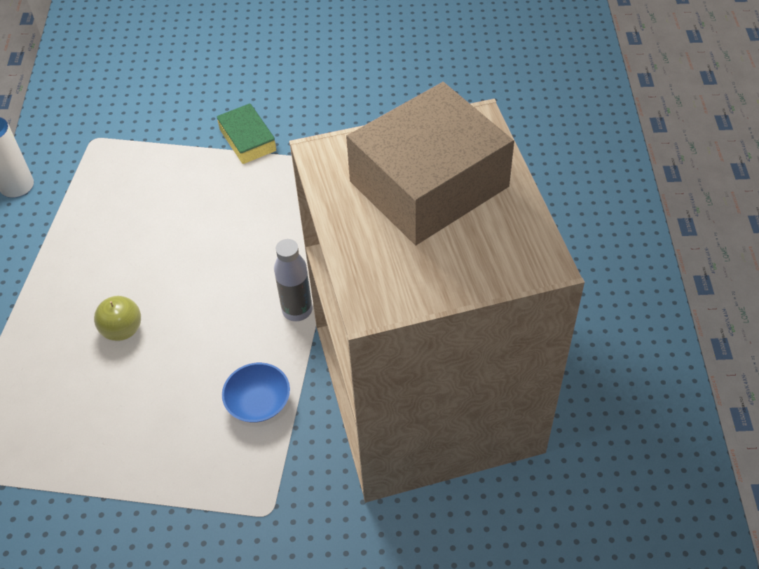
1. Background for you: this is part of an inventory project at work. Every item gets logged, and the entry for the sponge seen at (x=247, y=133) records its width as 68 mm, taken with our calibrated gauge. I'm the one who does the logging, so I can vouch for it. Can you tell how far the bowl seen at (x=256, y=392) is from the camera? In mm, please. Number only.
1336
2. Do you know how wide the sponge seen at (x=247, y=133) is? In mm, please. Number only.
68
